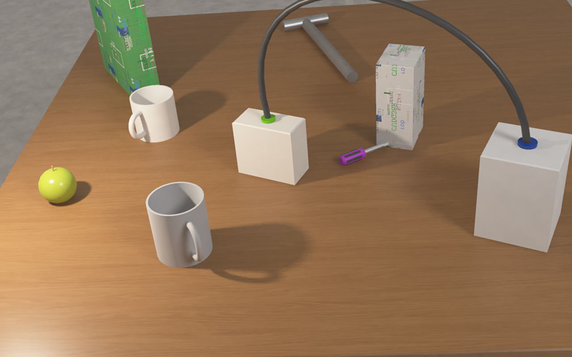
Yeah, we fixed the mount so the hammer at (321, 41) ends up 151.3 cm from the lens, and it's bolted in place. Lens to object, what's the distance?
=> 151.3 cm
